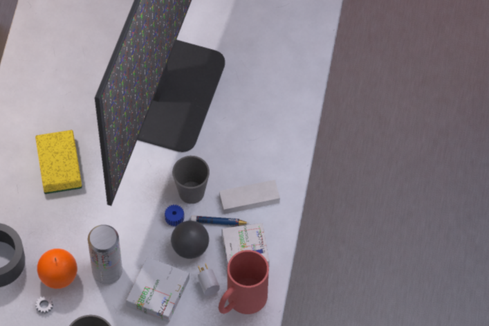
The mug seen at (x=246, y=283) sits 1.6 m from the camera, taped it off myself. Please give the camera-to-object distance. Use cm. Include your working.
Depth = 160.0 cm (given)
No estimate is needed, so the answer is 160.0 cm.
